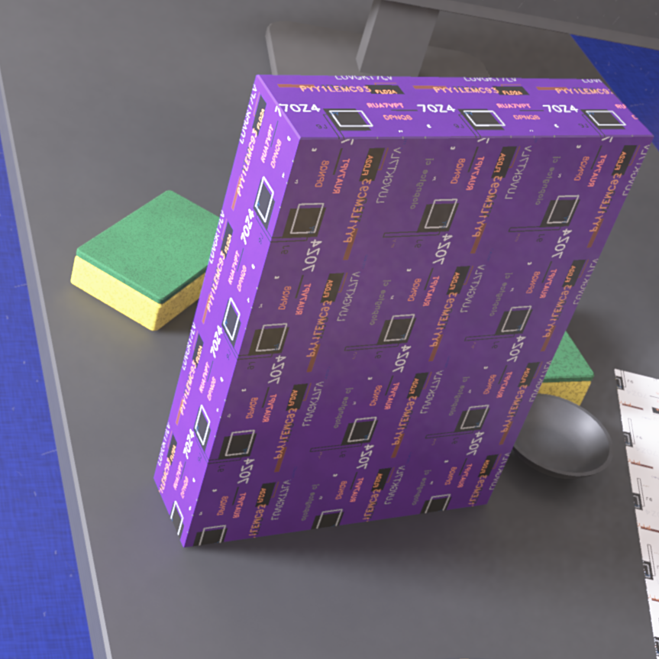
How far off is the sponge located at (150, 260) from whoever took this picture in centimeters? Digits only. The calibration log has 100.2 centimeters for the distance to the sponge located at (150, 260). 100.2
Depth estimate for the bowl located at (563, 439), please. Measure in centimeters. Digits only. 100.7
